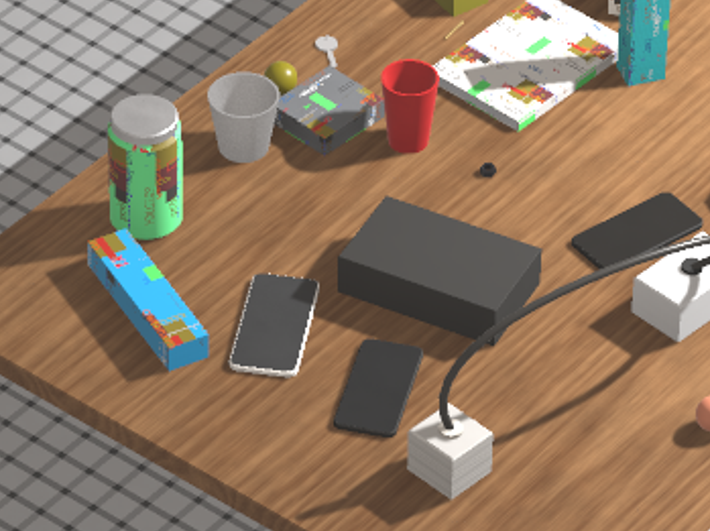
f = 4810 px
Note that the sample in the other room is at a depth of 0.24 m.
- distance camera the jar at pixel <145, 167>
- 5.34 m
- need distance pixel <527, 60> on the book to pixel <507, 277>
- 0.43 m
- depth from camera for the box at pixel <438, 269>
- 5.31 m
